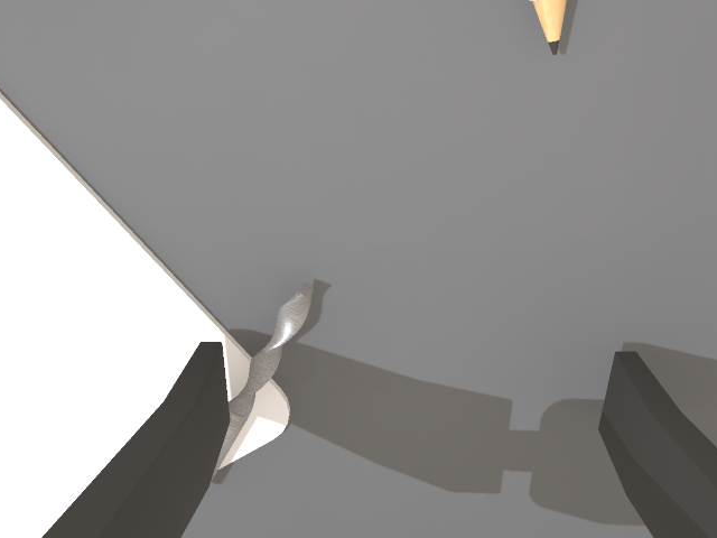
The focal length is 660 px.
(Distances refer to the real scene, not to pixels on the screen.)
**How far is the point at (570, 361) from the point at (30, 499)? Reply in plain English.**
A straight line from the point at (570, 361) to the point at (30, 499) would be 155 millimetres long.

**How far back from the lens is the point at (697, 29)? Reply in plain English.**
The camera sees the point at (697, 29) at a depth of 123 millimetres.

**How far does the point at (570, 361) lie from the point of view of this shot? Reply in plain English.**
The z-distance from the camera to the point at (570, 361) is 161 millimetres.

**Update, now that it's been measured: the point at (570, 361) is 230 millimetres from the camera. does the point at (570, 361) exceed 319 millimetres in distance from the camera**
No

